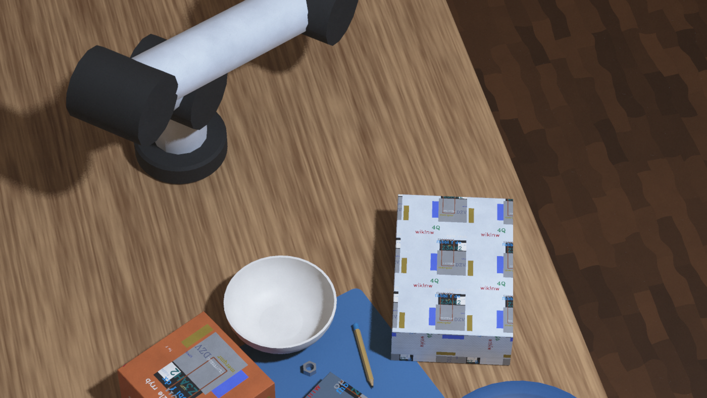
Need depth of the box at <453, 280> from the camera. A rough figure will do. 258cm
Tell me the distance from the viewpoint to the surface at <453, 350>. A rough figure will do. 256cm
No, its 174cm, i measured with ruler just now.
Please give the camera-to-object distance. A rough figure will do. 174cm
